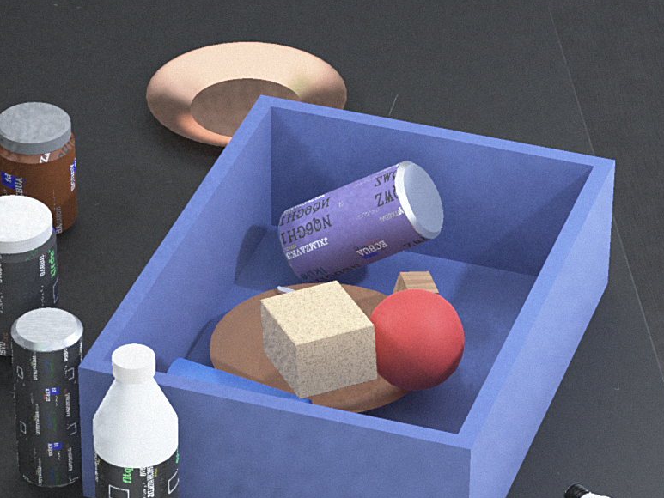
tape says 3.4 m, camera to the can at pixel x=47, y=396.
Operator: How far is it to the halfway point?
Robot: 1.7 m
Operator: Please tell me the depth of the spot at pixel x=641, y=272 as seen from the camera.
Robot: 5.89 m
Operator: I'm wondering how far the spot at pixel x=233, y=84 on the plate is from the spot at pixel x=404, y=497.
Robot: 0.88 m
